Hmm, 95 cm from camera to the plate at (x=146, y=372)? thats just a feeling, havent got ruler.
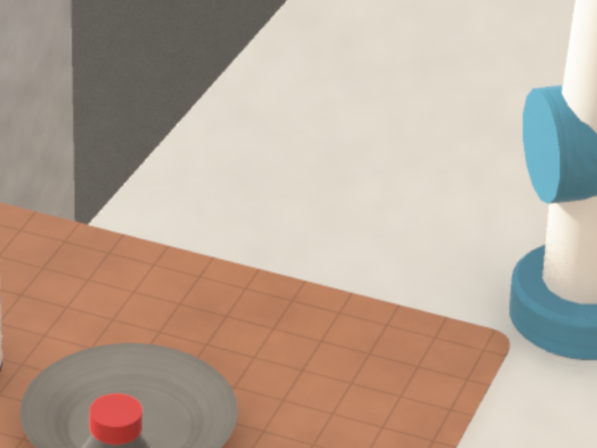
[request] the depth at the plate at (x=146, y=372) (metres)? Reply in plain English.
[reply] Relative to the camera, the plate at (x=146, y=372) sits at a depth of 1.89m.
